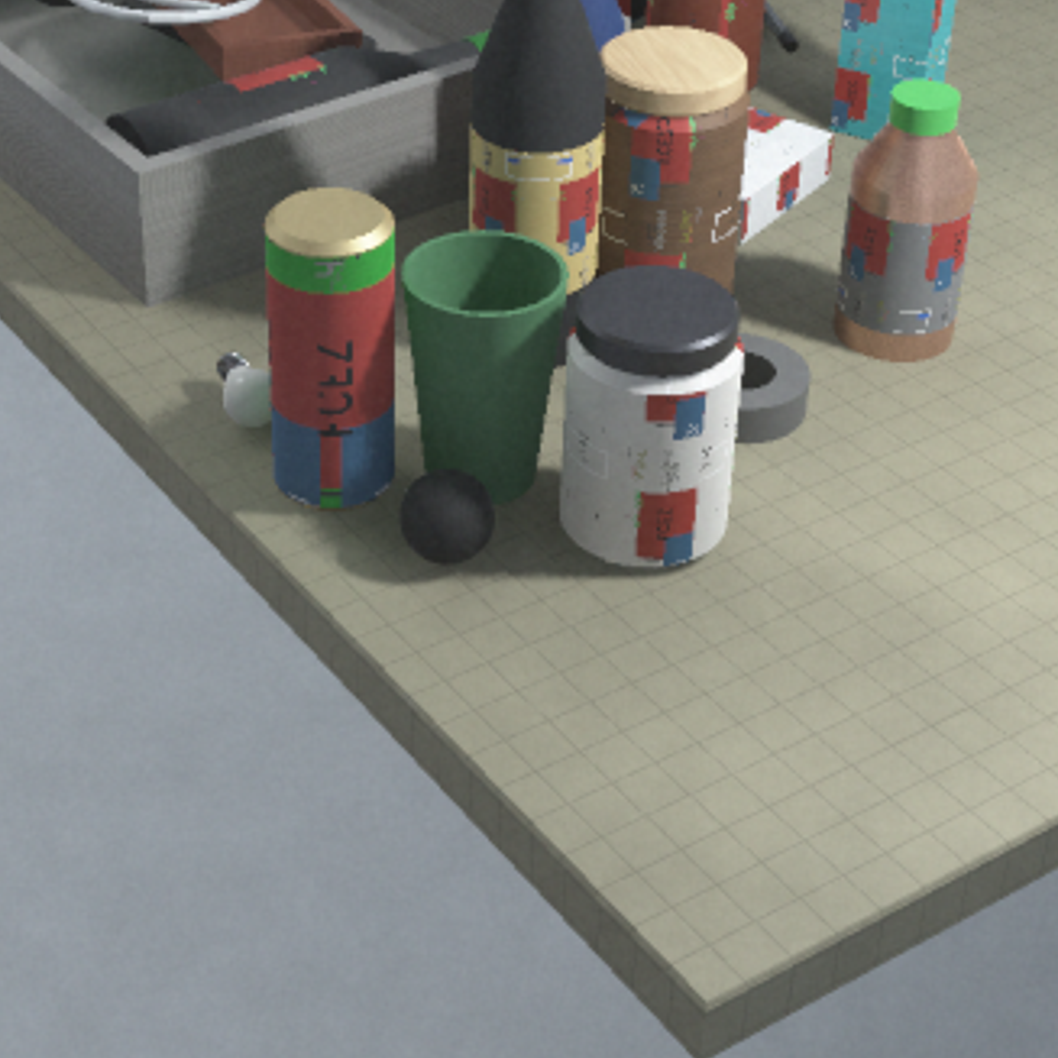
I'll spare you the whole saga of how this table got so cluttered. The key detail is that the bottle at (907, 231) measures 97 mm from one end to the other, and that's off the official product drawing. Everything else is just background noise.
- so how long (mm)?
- 97 mm
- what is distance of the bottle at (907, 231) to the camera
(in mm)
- 765 mm
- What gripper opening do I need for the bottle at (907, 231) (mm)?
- 39 mm
